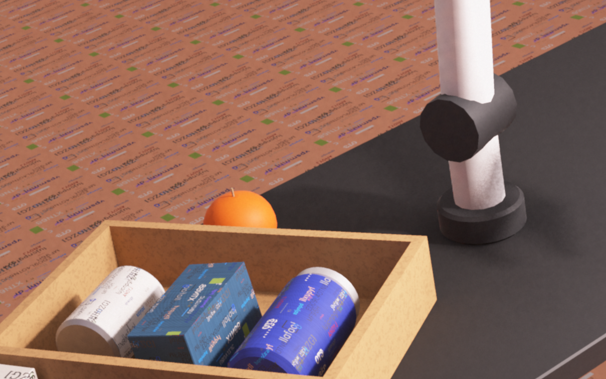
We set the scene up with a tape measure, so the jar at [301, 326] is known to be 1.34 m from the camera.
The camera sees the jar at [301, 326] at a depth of 1.34 m.
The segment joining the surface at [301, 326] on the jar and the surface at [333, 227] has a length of 0.34 m.
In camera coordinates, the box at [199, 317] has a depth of 1.36 m.
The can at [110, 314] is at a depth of 1.43 m.
